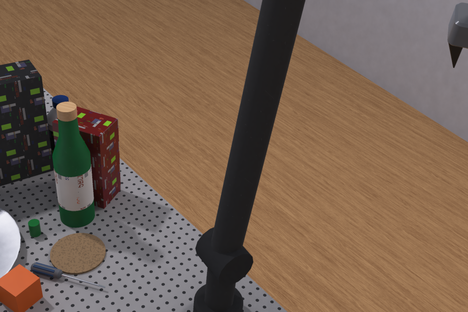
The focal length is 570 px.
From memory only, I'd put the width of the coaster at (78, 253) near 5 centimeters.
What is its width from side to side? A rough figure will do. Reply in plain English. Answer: It measures about 9 centimeters.
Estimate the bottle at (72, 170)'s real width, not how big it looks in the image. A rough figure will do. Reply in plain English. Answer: It measures about 6 centimeters.
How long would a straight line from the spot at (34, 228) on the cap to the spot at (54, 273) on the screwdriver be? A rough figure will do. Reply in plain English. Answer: About 10 centimeters.
